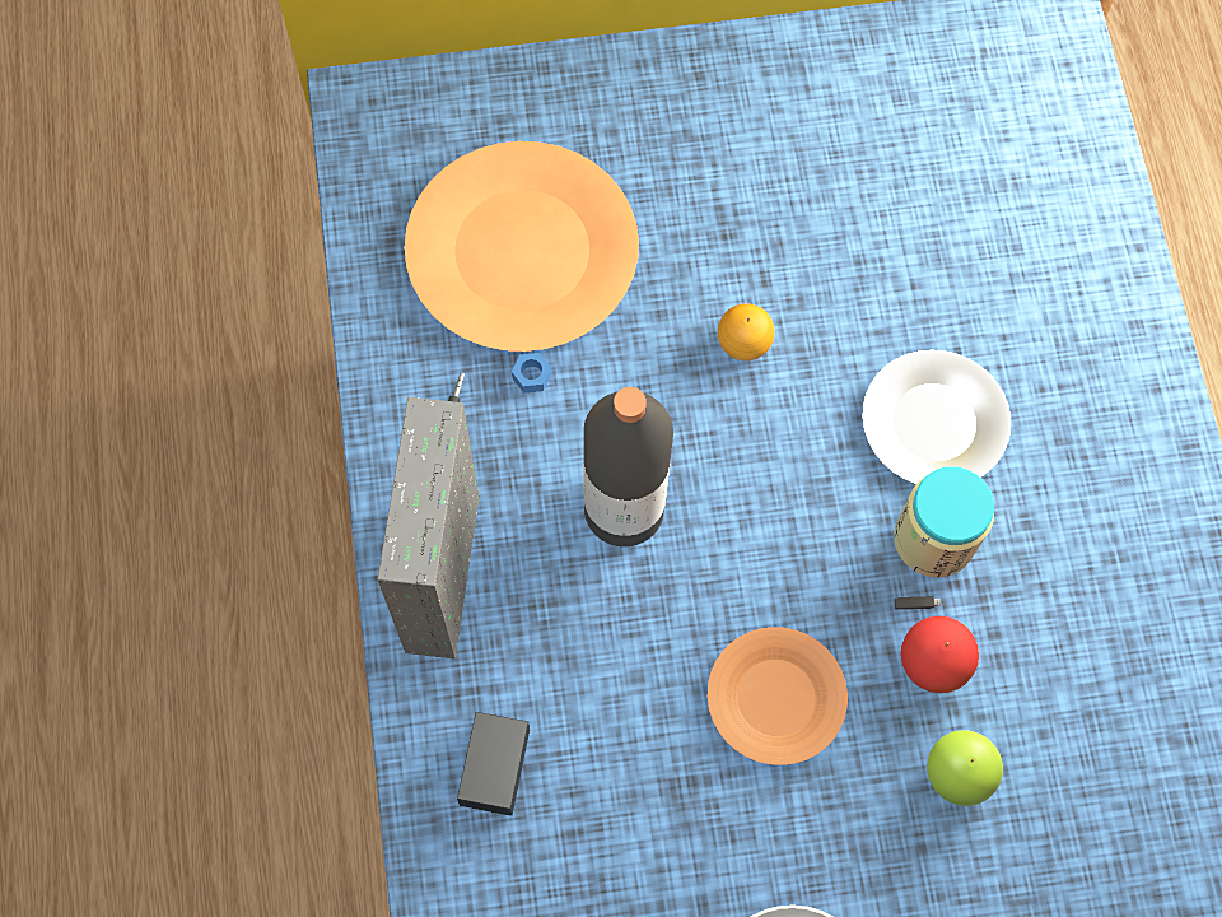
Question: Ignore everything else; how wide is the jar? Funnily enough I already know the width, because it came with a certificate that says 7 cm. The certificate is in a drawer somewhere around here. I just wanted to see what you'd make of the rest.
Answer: In reality, the jar is 7 cm wide.

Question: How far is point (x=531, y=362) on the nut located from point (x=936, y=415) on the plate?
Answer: Going straight from point (x=531, y=362) on the nut to point (x=936, y=415) on the plate covers 38 cm.

